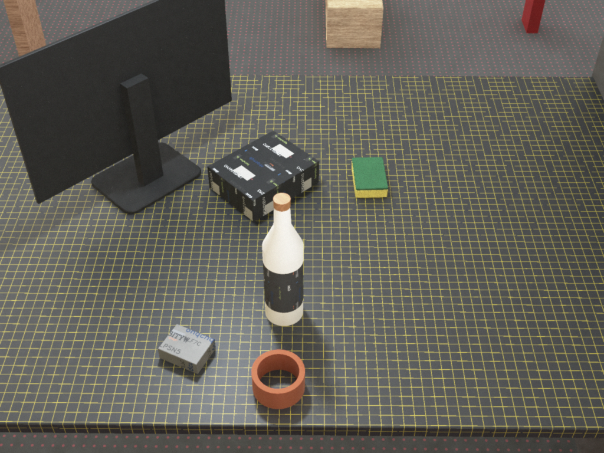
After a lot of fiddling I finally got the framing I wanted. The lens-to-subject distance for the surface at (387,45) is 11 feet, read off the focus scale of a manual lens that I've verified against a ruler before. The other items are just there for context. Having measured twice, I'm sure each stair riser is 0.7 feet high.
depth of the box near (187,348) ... 4.2 feet
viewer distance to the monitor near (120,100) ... 4.8 feet
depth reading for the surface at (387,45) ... 11 feet
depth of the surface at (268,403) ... 4 feet
